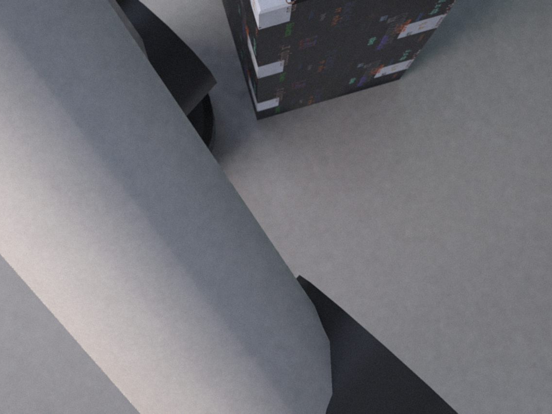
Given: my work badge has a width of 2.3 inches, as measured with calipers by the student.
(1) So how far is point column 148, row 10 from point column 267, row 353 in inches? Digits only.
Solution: 7.8
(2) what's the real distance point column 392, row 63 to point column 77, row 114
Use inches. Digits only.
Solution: 11.6
